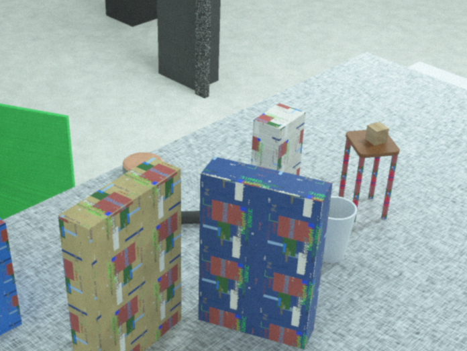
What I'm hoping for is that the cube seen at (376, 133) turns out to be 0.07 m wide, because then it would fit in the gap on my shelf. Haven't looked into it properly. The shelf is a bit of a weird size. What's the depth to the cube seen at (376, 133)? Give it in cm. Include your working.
Actual size ≈ 4.0 cm
Endpoints: (366, 131), (387, 135)
Size in pixels = √((387 - 366)² + (135 - 131)²) = 21 px
Focal length ≈ 830 px
Depth = focal length × actual size / size in pixels = 830 × 4.0 / 21 = 158.1 cm
